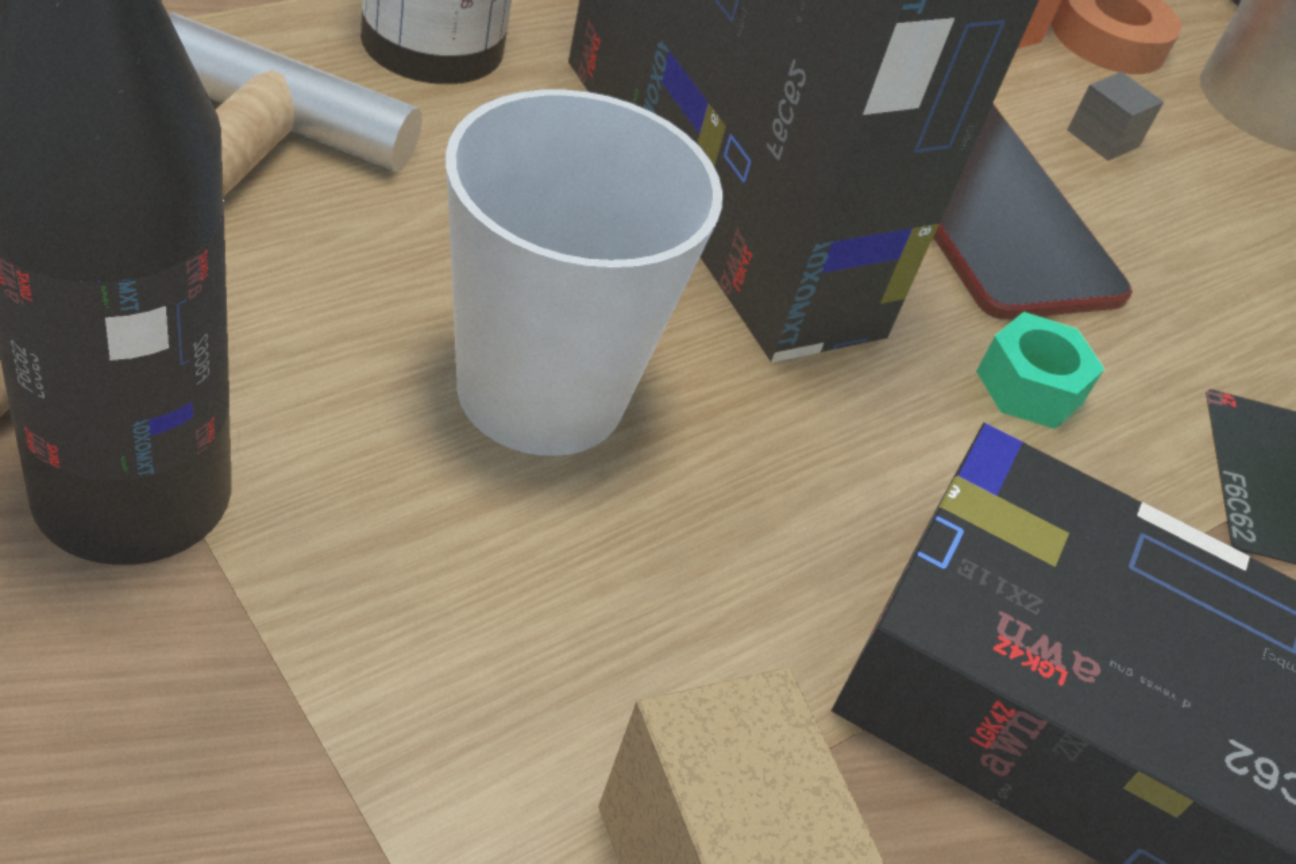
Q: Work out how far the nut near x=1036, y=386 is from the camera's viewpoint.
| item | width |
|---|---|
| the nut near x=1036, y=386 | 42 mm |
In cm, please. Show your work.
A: True size ~ 4.2 cm, as given
Opposite edges: (991, 341), (1086, 398)
Apparent size = sqrt((1086 - 991)**2 + (398 - 341)**2) = 111 px
Focal length ~ 1410 px
Distance from the camera = focal length * true size / apparent size = 1410 * 4.2 / 111 = 53.4 cm
